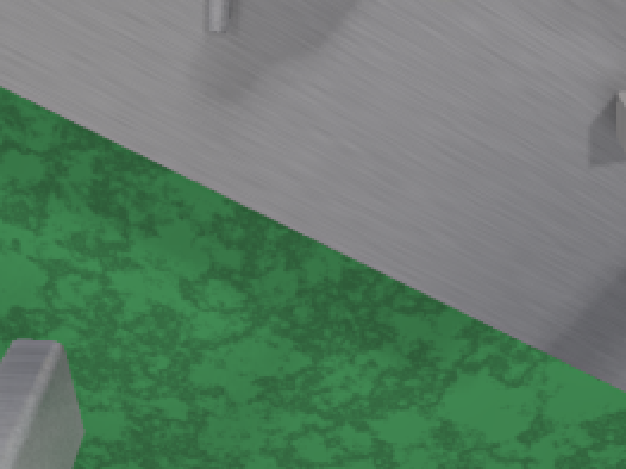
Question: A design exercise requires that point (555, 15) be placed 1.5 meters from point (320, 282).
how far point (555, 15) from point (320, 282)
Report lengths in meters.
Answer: 1.093 meters

